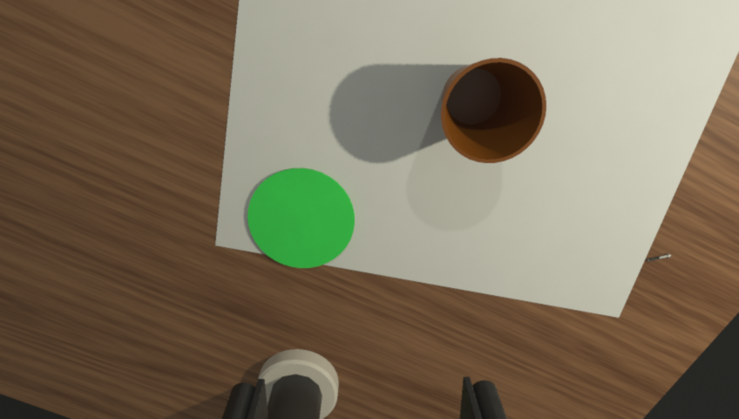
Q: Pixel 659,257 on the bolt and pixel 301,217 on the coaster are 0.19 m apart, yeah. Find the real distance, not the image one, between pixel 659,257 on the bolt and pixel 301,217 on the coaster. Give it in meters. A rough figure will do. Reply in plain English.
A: A string stretched from pixel 659,257 on the bolt to pixel 301,217 on the coaster would measure 0.19 m.
